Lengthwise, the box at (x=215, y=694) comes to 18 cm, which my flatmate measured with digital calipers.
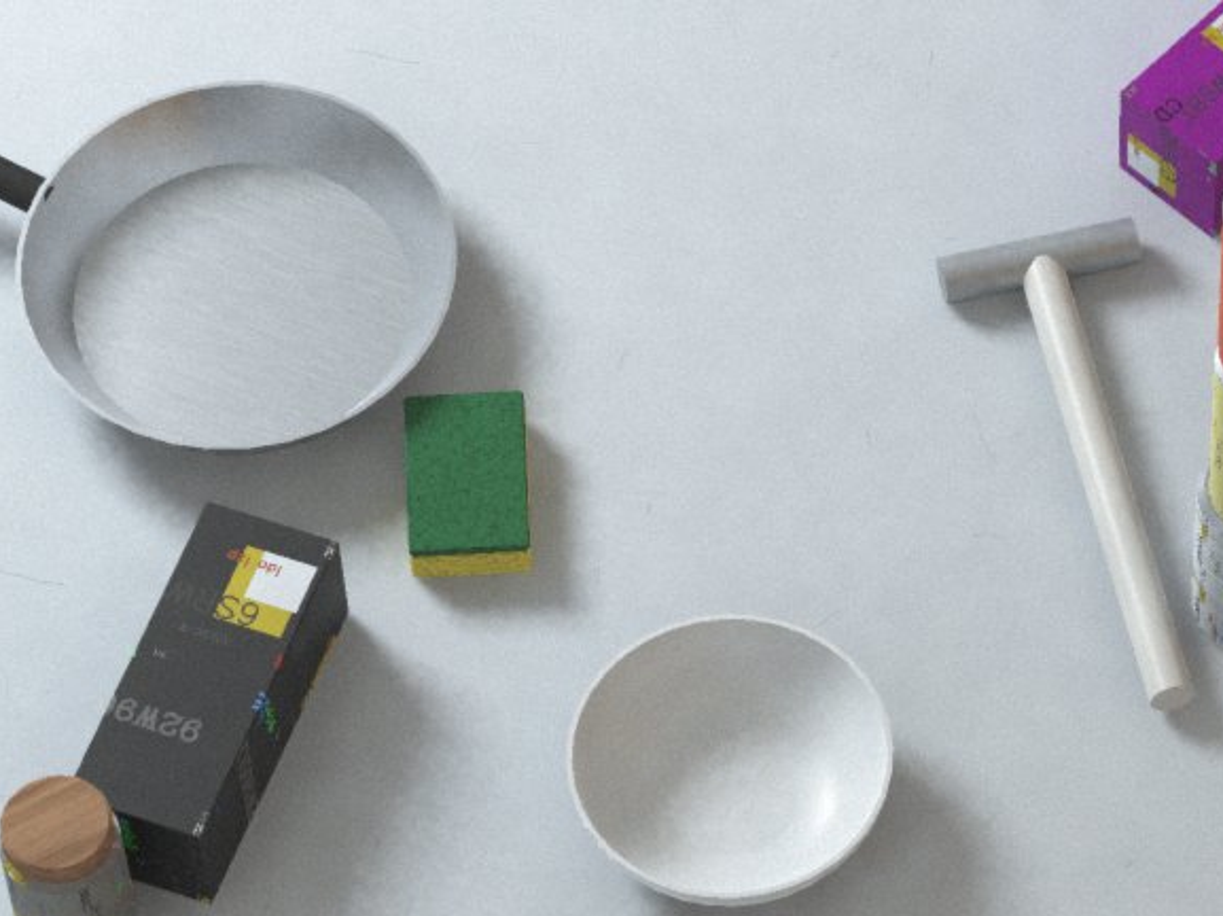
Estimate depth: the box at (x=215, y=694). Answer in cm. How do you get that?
Actual size = 18.0 cm (given)
Endpoints: (129, 868), (289, 528)
Size in the image = sqrt((289 - 129)**2 + (868 - 528)**2) = 376 px
Focal length ~ 7720 px
Distance from the camera = focal length * actual size / size in the image = 7720 * 18.0 / 376 = 369.6 cm
